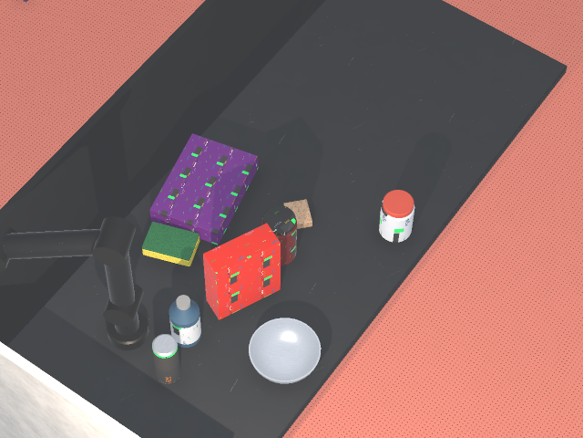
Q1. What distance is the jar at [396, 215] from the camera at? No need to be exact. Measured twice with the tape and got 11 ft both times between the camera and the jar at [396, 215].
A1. 11 ft

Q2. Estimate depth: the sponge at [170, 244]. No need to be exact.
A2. about 11 ft

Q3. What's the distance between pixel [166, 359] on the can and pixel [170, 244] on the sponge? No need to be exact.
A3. about 1 ft

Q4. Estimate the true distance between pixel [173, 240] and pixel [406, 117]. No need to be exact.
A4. about 2 ft

